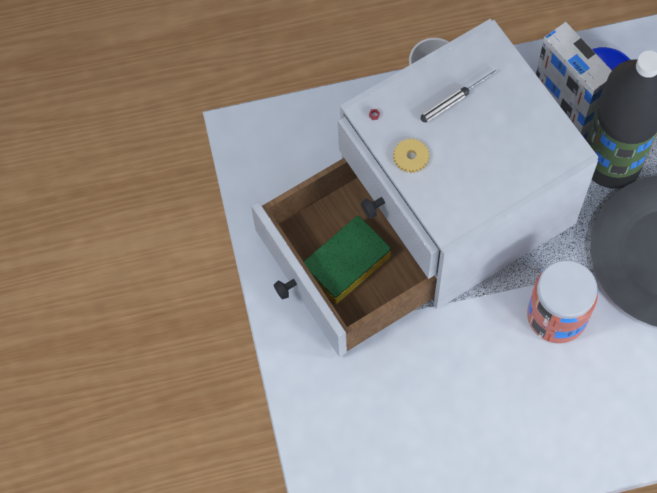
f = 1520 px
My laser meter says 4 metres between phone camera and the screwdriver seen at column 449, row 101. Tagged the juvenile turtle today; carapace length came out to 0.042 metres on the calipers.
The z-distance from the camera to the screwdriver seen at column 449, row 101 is 4 metres.
